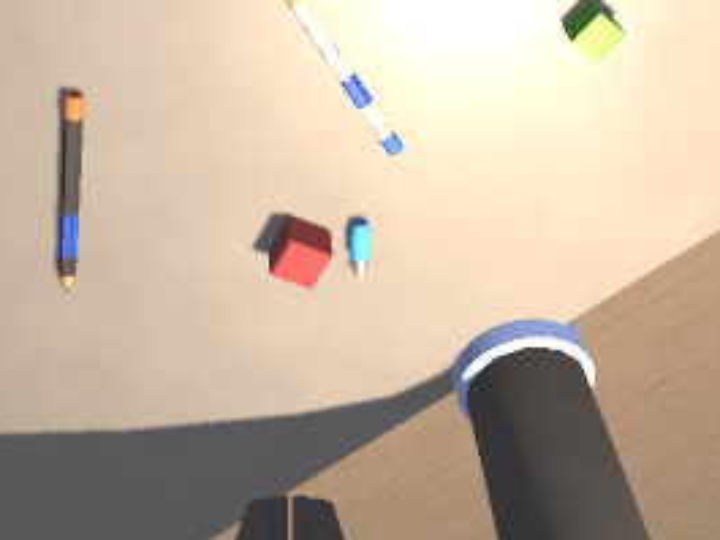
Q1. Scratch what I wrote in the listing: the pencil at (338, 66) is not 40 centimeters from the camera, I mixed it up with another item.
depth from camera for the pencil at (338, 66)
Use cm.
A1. approx. 45.3 centimeters

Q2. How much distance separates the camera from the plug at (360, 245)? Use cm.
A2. approx. 52 centimeters

